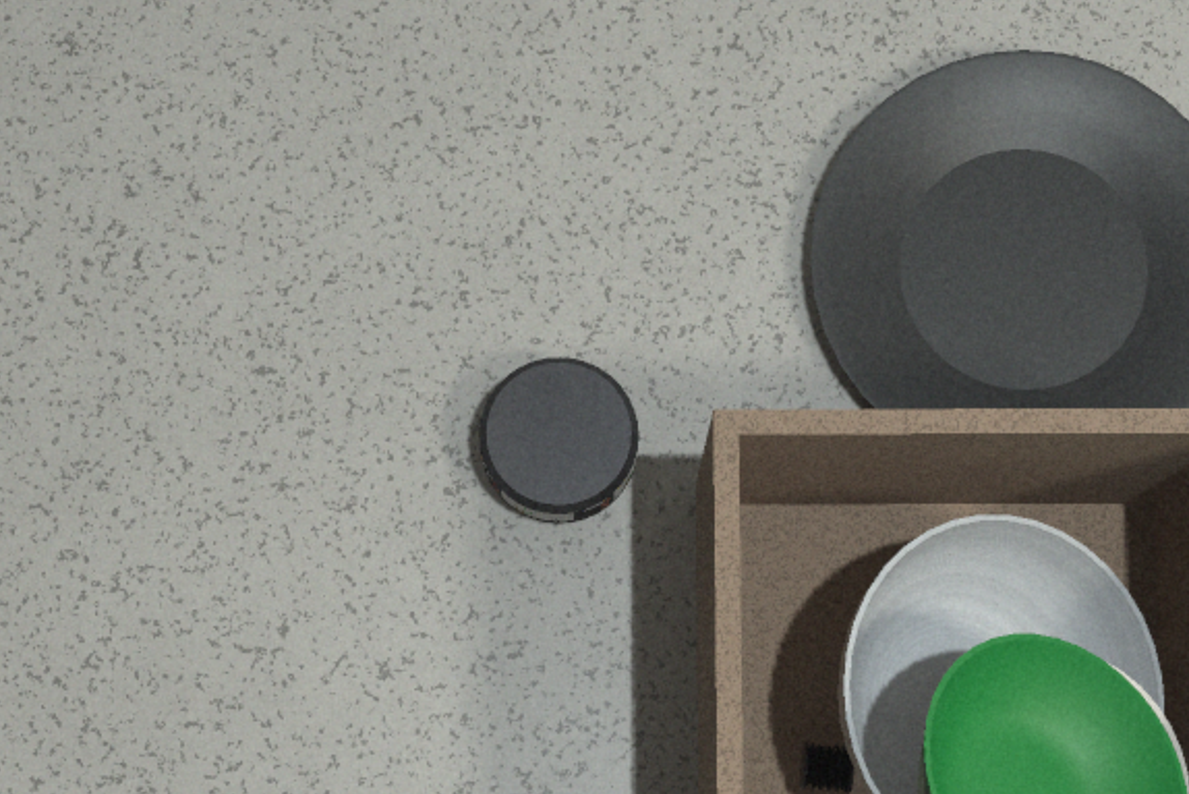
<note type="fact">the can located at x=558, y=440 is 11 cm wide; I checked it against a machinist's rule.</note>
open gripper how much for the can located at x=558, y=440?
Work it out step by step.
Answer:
Real span ≈ 11.0 cm (your figure)
So the width is 11.0 cm.
